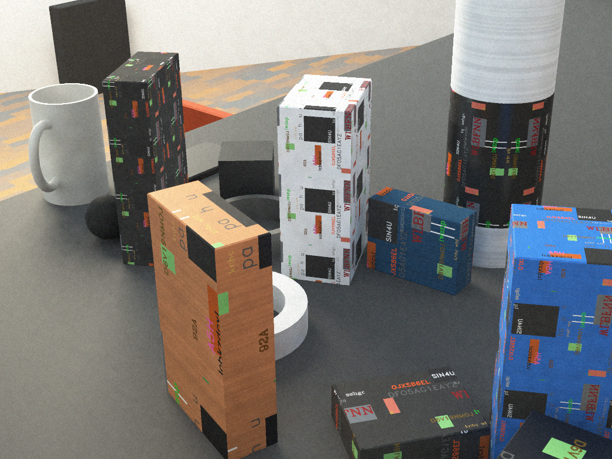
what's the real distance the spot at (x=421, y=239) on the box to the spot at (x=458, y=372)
13.7 cm
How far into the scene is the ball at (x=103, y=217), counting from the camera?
83.8 cm
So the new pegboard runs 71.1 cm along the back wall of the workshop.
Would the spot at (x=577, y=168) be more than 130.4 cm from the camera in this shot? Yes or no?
no
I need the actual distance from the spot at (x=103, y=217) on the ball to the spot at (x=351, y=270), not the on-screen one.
24.1 cm
